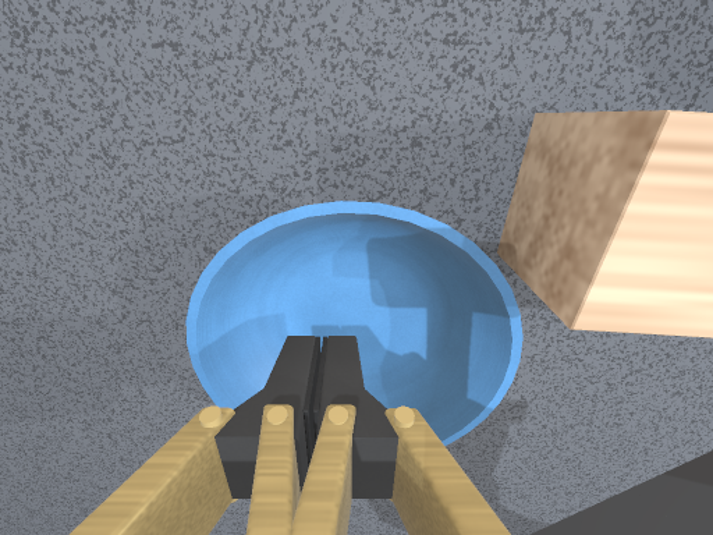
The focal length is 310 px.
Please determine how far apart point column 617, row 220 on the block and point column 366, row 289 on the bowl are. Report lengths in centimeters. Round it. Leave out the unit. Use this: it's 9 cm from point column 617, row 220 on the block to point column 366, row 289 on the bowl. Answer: 9
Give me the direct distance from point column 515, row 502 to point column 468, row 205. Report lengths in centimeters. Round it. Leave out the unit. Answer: 22
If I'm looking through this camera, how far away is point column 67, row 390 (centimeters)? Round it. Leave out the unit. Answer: 18
